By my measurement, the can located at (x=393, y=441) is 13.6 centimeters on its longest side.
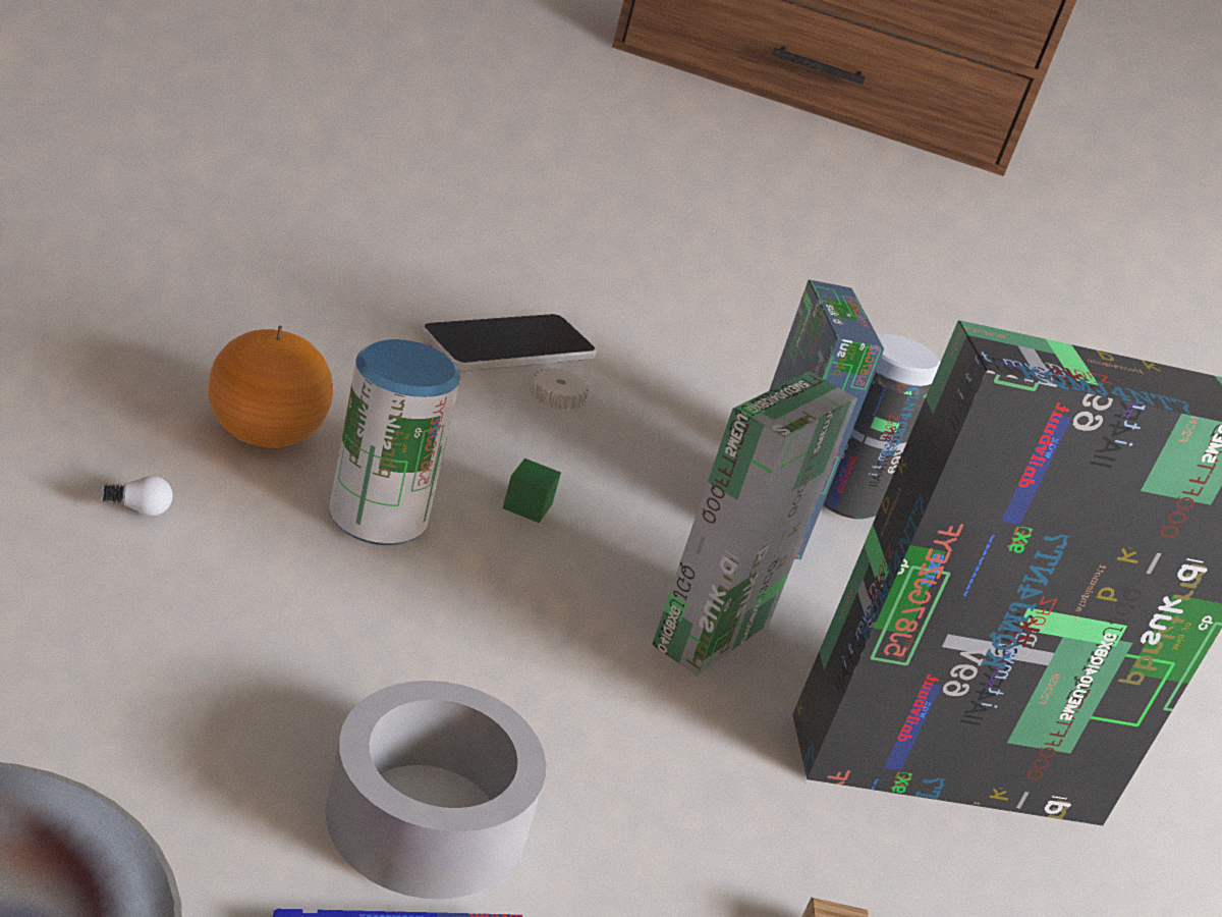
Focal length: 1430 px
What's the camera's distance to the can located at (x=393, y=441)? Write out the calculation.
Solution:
Real span ≈ 13.6 cm (from the question)
Opposite edges: (373, 543), (413, 341)
Span in the image = sqrt((413 - 373)^2 + (543 - 341)^2) = 206 px
Depth = focal length * real span / span in the image = 1430 * 13.6 / 206 = 94.4 cm
